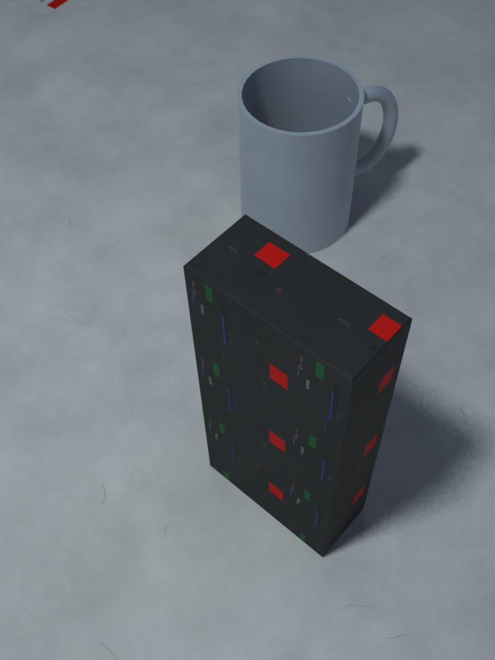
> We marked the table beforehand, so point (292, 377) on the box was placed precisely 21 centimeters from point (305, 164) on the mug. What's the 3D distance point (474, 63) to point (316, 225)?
25.9 centimeters
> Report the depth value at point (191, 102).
63.5 centimeters
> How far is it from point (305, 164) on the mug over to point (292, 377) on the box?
21 centimeters
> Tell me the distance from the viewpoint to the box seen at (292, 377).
29.6 centimeters
